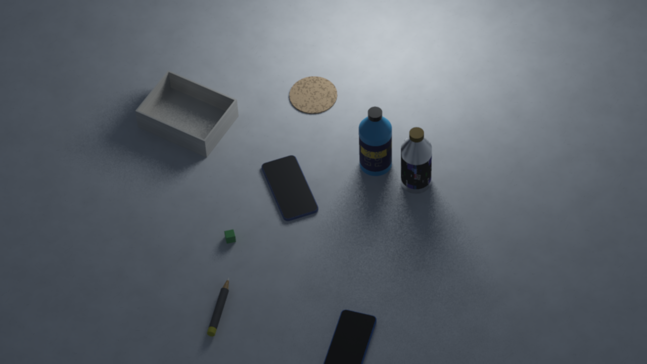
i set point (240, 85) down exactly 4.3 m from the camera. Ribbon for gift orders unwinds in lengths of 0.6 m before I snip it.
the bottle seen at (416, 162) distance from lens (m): 4
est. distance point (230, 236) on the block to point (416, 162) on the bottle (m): 0.4
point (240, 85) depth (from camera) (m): 4.3
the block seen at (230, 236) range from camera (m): 4
